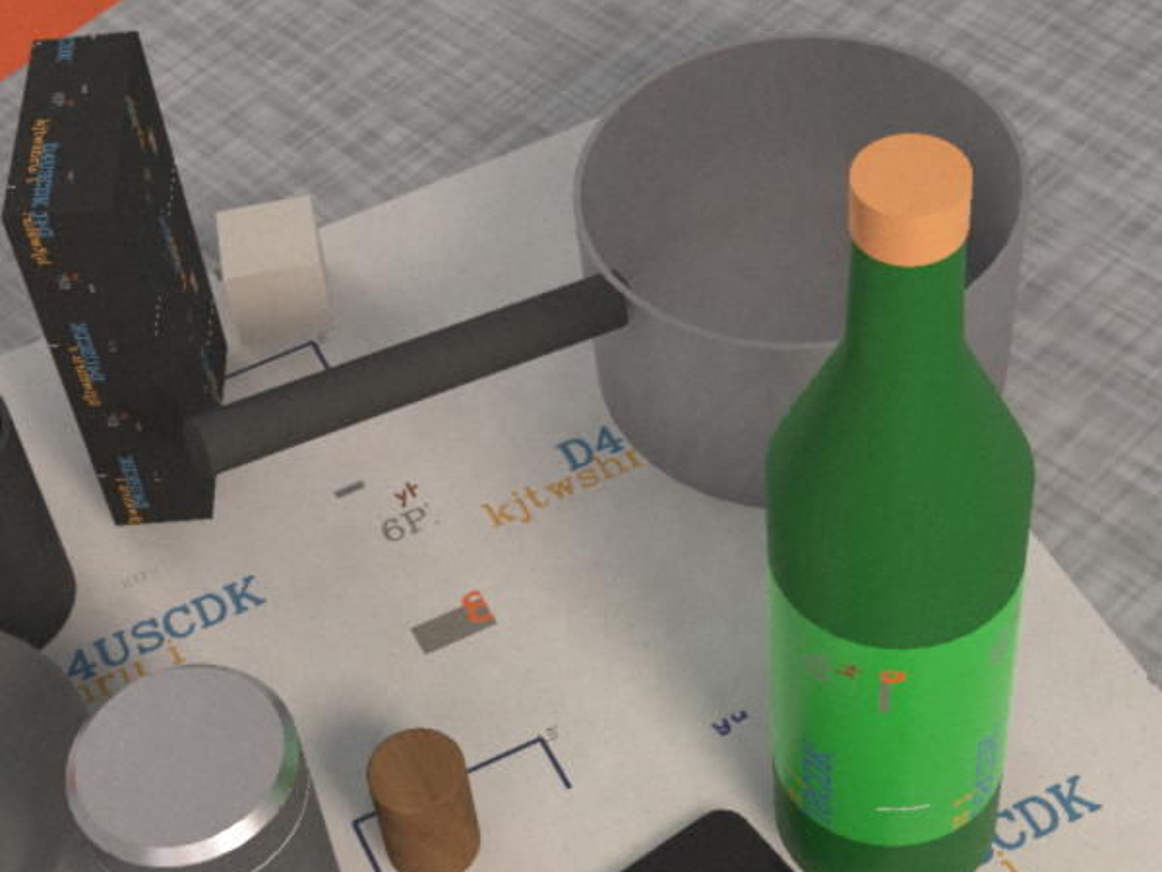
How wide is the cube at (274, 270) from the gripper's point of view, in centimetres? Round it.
about 4cm
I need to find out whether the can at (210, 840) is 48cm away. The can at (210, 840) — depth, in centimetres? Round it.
about 71cm
